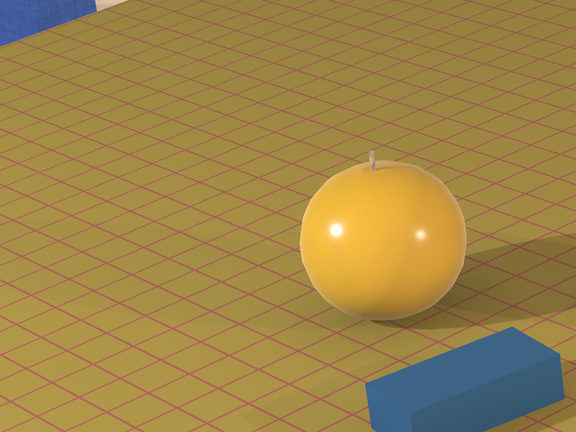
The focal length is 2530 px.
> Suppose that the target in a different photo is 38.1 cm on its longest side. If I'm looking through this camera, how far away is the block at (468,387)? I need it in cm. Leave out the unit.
115.4
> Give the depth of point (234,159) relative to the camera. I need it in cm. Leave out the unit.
151.4
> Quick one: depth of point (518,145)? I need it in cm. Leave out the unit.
147.2
